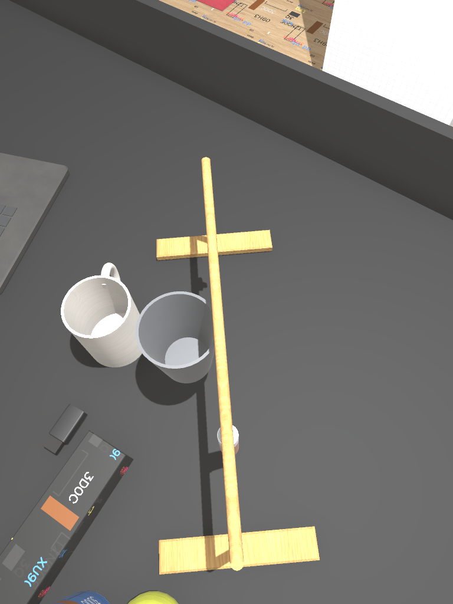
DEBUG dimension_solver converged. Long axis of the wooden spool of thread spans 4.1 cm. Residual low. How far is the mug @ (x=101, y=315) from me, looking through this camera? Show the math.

Actual size ~ 11.7 cm
Edges: (81, 280), (127, 364)
Size in the image = sqrt((127 - 81)**2 + (364 - 280)**2) = 96 px
Focal length ~ 440 px
Depth = focal length * actual size / size in the image = 440 * 11.7 / 96 = 53.6 cm
